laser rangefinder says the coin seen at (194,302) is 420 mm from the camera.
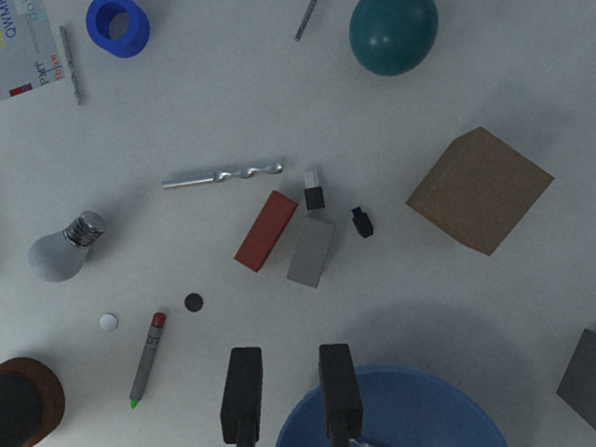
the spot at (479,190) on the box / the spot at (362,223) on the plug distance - 118 mm
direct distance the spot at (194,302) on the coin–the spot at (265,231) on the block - 125 mm
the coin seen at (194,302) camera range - 420 mm
